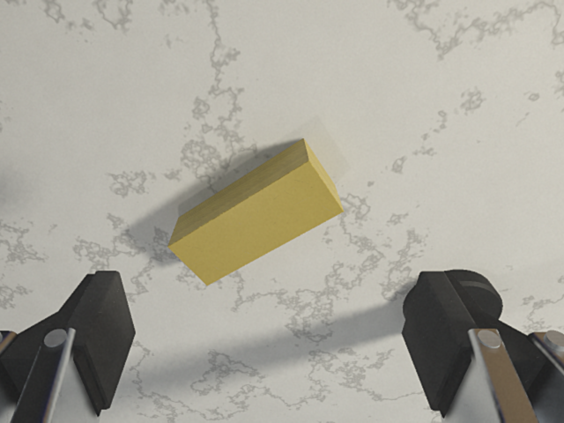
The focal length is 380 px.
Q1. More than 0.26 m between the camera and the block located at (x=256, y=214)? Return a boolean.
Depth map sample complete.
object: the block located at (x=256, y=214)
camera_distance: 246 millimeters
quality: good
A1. False.

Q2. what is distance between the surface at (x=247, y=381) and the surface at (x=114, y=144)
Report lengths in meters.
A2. 0.28 m

